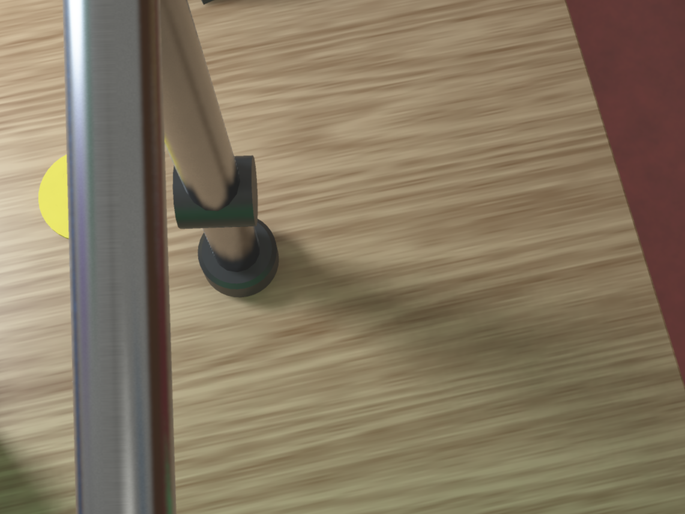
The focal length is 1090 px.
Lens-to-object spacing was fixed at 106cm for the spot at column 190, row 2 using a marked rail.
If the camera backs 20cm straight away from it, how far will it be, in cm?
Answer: 126cm
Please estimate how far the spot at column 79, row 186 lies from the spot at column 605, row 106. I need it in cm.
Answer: 168cm
